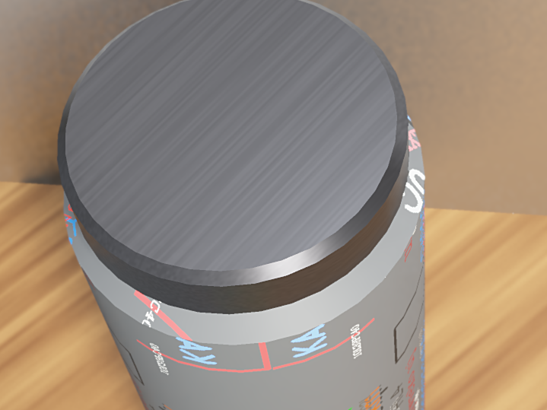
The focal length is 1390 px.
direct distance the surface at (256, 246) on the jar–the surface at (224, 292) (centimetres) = 1
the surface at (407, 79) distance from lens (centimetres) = 36.3
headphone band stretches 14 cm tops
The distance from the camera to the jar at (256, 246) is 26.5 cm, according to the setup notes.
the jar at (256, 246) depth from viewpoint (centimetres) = 26.5
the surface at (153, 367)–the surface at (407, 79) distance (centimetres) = 13.3
